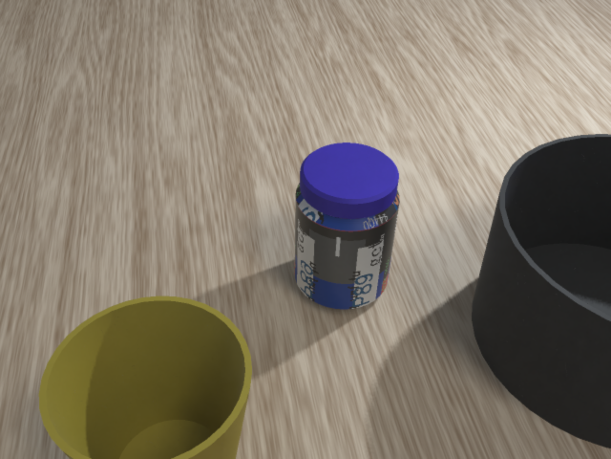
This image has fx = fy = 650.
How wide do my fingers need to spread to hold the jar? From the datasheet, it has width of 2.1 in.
2.1 in
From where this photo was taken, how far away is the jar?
13 in
